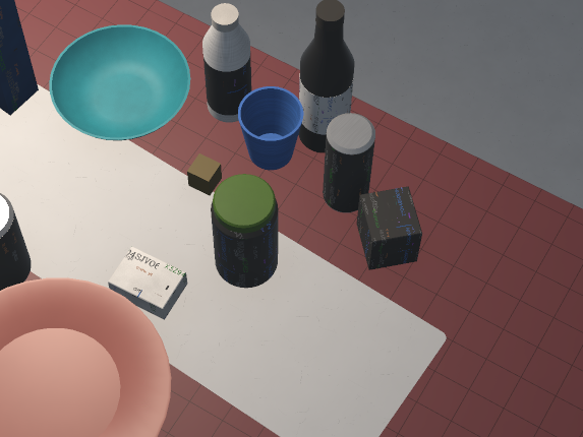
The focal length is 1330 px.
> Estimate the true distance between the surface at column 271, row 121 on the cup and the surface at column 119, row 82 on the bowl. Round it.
20 centimeters
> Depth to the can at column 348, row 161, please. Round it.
143 centimeters
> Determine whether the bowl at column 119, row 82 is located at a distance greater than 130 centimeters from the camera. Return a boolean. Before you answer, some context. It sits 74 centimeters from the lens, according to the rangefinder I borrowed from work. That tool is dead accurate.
false
